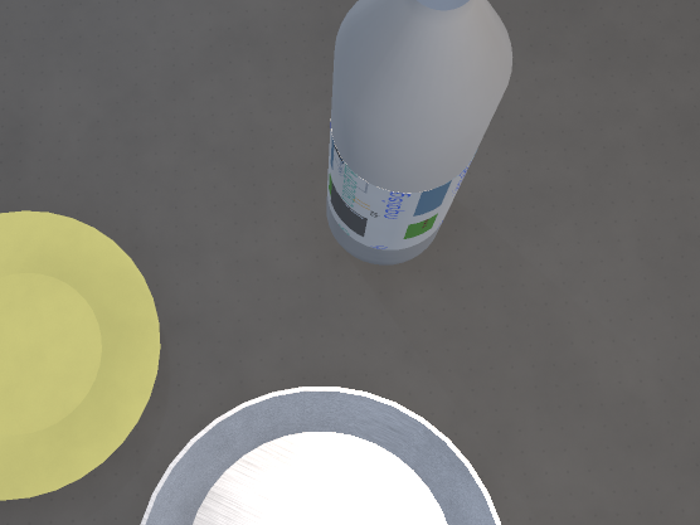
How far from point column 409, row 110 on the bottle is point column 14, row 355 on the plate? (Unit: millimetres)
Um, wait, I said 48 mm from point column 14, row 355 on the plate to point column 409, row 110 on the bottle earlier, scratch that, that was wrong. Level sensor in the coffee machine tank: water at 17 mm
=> approx. 365 mm
